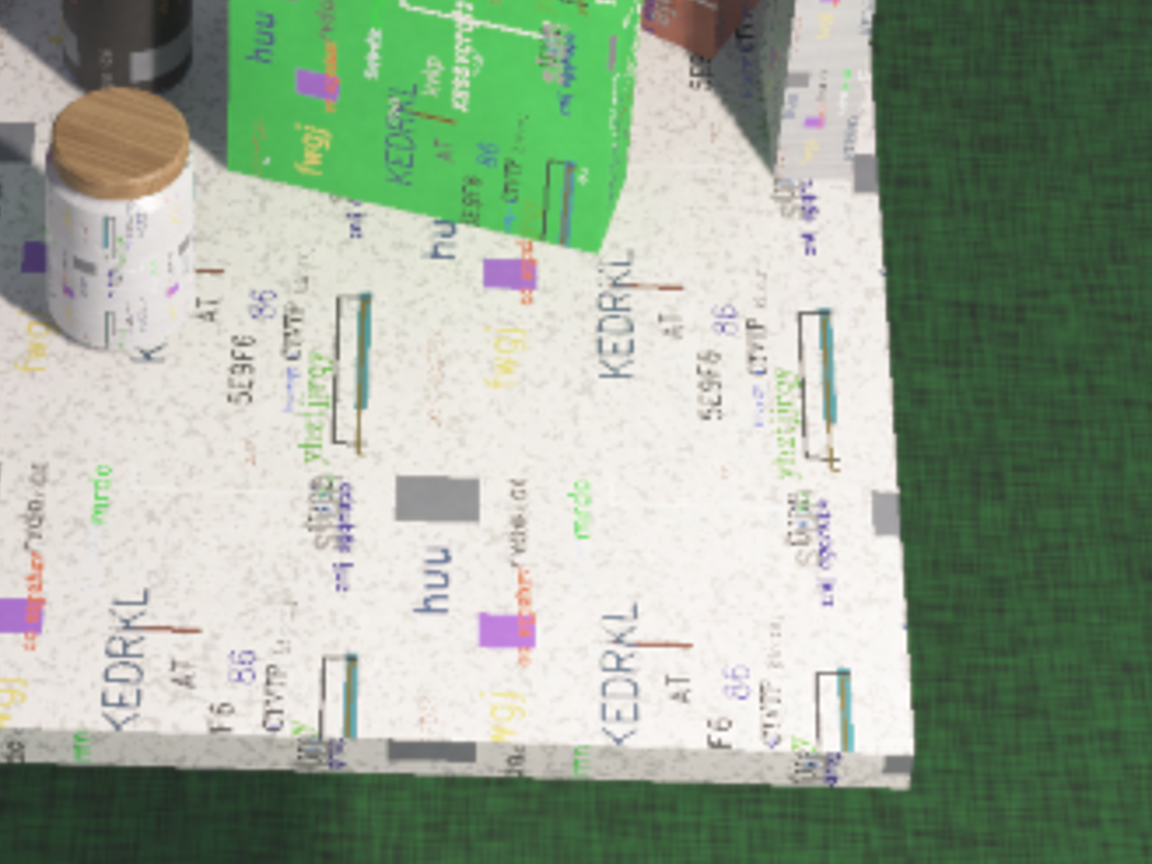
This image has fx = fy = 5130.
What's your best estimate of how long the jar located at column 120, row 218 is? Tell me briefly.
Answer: Along its longest axis, the jar located at column 120, row 218 measures 0.13 metres.
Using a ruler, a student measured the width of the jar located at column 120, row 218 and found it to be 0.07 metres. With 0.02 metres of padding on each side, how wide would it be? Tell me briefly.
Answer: That would be 0.11 metres.
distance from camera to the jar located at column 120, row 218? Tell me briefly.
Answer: The camera is separated from the jar located at column 120, row 218 by 2.49 metres.
